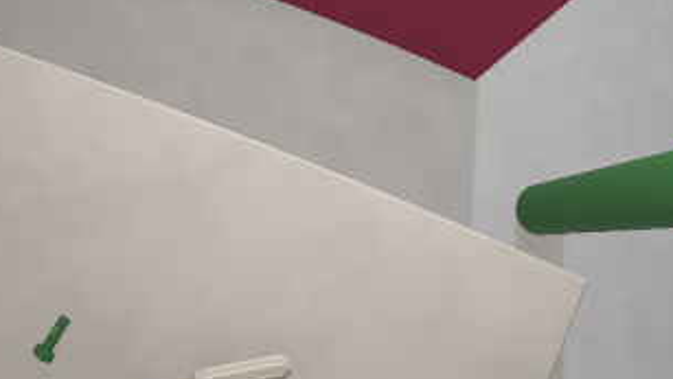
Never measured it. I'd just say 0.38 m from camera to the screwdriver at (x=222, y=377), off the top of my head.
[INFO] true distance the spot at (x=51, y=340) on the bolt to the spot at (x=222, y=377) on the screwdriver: 0.112 m
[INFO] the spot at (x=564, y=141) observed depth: 1.143 m
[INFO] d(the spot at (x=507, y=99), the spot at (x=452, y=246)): 0.789 m
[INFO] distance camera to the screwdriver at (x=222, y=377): 0.376 m
